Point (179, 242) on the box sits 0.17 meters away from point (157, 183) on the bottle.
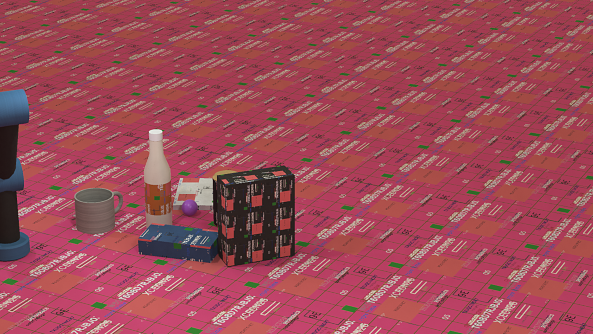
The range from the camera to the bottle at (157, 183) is 3.02 meters.
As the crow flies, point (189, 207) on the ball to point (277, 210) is 0.3 meters.
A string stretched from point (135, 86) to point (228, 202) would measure 1.25 meters.
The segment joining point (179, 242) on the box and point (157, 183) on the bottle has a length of 0.17 meters.
